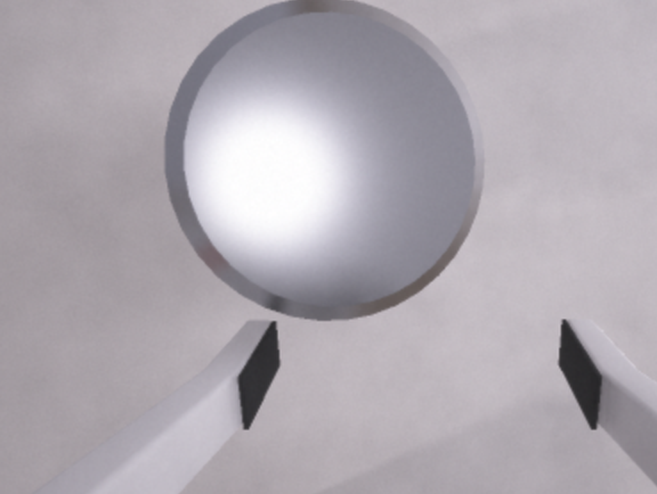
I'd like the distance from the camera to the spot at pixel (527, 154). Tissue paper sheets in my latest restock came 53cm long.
23.8cm
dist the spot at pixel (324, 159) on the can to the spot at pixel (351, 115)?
1cm
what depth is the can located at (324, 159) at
10.6cm
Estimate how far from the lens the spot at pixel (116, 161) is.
21.8cm
